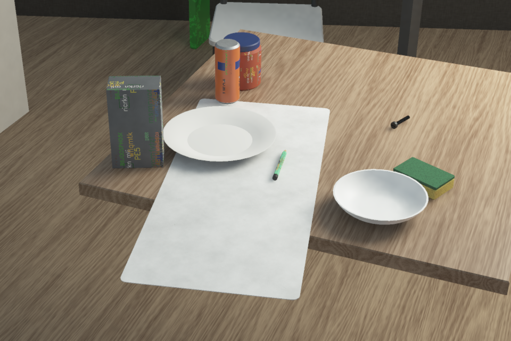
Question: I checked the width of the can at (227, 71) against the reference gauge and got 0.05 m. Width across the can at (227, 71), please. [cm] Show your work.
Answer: True span ≈ 5.0 cm, as given
No estimate is needed, so the answer is 5.0 cm.
